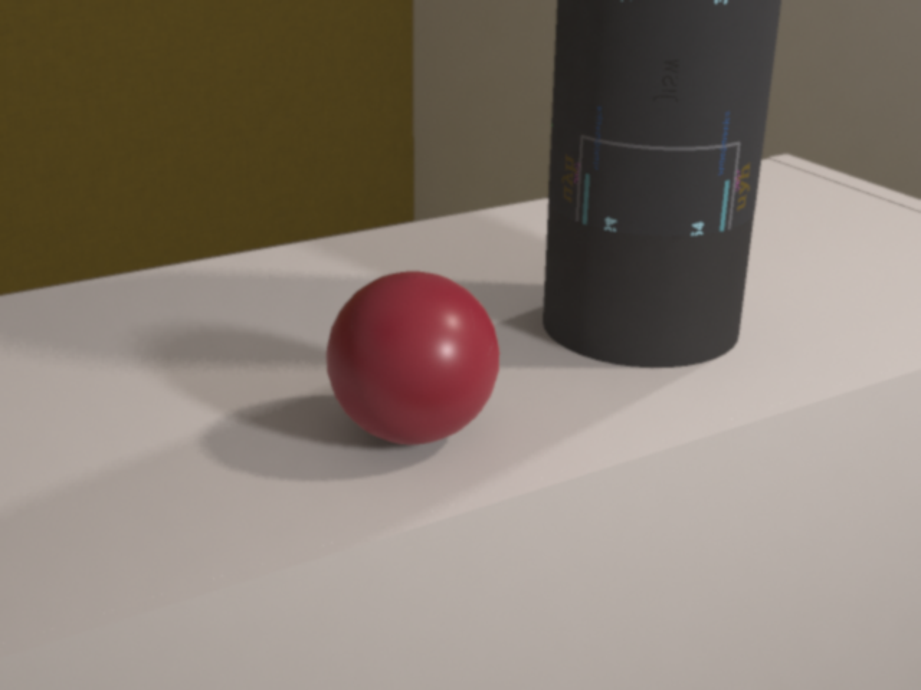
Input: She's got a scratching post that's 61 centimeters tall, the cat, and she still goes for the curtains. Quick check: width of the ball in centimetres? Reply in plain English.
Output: 4.1 centimeters wide.
